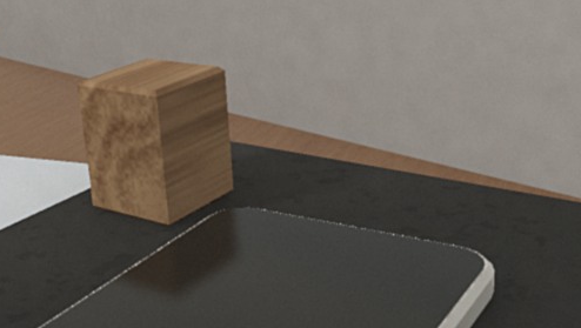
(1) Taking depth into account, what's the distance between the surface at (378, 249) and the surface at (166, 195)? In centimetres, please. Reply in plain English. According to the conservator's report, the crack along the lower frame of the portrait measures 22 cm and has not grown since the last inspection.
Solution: Roughly 6.4cm.
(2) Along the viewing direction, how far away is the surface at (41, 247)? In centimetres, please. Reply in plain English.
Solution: About 23.7cm.
